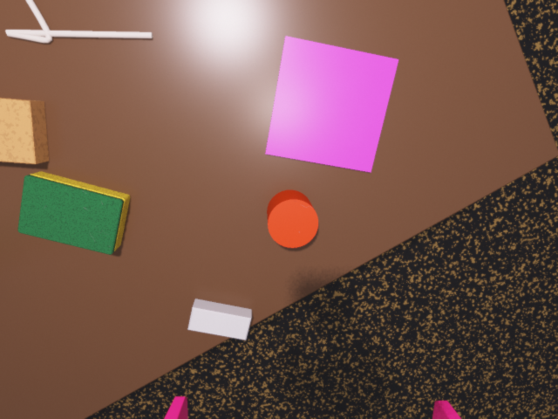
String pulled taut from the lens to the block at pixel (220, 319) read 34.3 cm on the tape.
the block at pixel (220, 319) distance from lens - 34.3 cm
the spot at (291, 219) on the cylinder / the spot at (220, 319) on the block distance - 12.2 cm
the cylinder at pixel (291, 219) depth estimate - 30.2 cm
